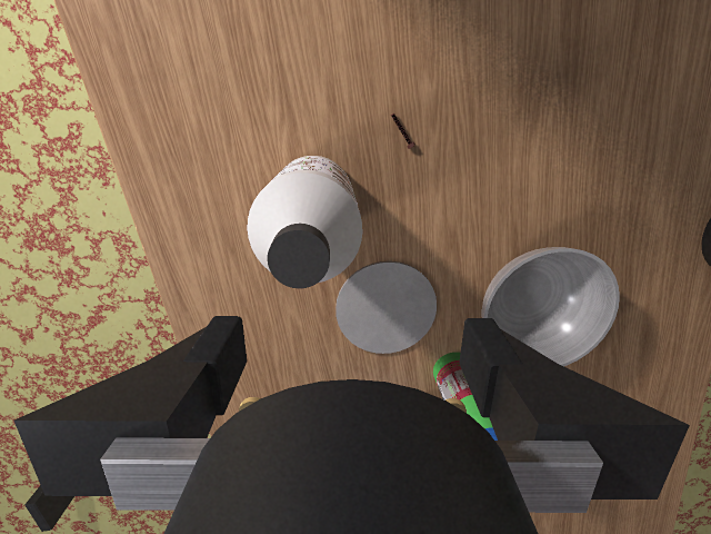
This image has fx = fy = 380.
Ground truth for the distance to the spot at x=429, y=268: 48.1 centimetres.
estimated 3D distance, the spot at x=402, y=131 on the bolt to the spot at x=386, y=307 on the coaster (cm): 21.3
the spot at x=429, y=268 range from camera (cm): 48.1
